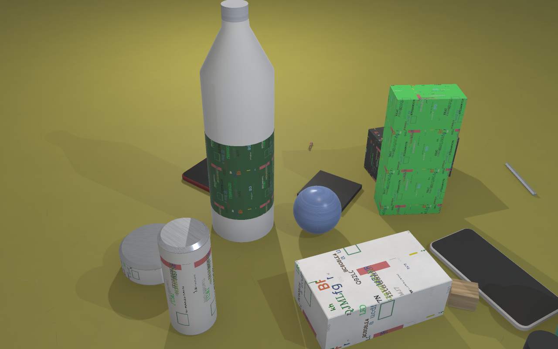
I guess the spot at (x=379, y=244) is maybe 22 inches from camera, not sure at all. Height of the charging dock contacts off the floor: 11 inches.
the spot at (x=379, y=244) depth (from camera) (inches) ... 25
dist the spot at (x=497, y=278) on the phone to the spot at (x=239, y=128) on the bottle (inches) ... 15
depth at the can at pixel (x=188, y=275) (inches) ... 21
